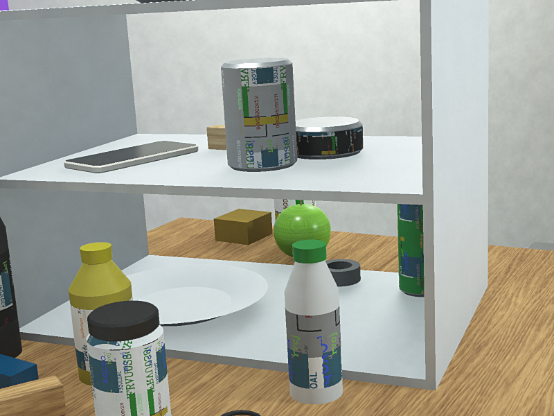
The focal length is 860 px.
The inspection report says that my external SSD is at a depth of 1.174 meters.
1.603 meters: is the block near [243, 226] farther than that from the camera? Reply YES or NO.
NO
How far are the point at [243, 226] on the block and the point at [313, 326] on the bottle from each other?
0.535 meters
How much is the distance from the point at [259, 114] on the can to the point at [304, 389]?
0.276 meters
